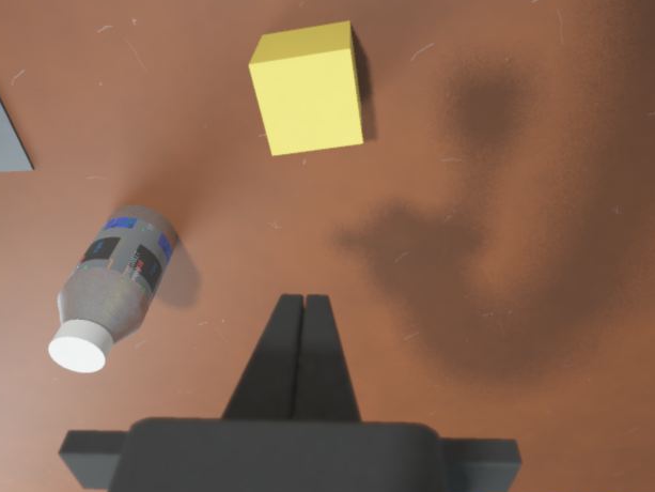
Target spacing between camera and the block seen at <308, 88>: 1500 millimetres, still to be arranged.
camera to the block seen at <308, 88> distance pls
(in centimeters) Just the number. 24.9
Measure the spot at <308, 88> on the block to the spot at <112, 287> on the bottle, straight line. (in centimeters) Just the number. 16.1
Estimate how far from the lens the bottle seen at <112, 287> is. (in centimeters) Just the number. 29.6
